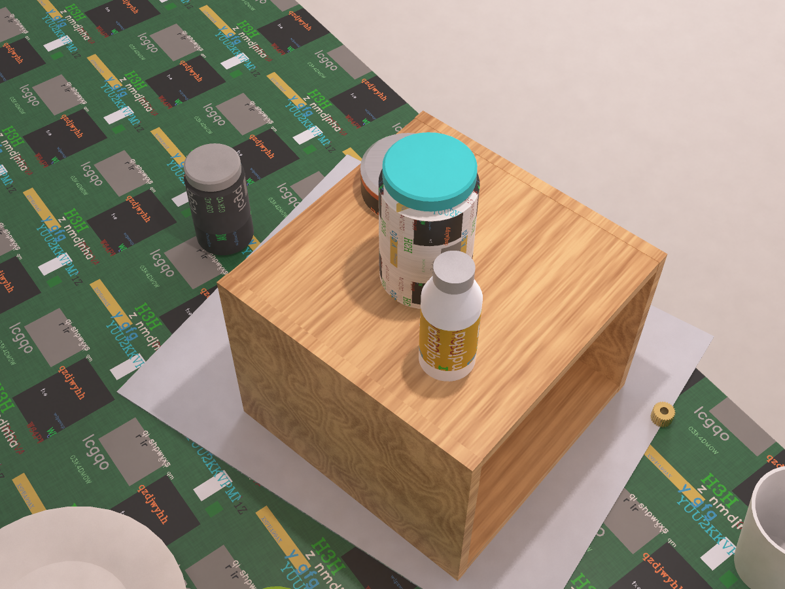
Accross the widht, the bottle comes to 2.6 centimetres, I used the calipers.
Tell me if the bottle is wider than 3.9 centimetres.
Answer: no
